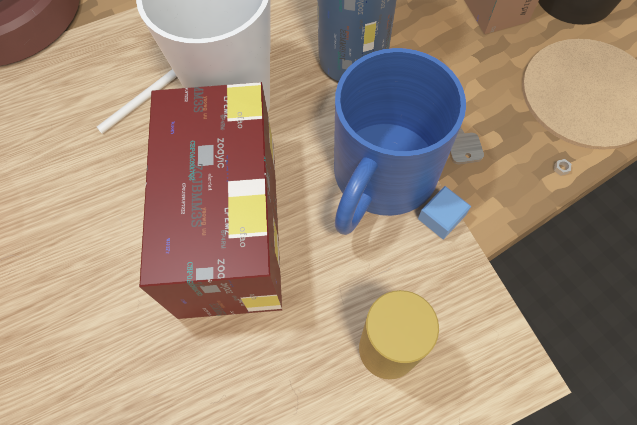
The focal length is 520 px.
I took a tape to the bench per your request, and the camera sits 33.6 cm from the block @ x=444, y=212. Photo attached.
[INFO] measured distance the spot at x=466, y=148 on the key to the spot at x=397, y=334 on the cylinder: 17.2 cm.
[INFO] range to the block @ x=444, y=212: 33.6 cm.
